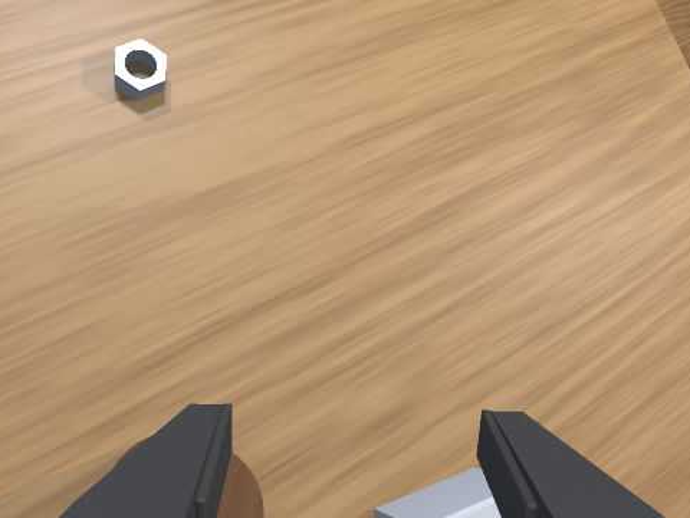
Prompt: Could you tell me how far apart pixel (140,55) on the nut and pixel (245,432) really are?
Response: I get 13.1 cm.

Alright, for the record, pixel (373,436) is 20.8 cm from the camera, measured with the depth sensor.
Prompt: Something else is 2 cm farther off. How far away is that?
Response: It works out to 22.8 cm.

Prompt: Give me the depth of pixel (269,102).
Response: The camera is 21.5 cm from pixel (269,102).

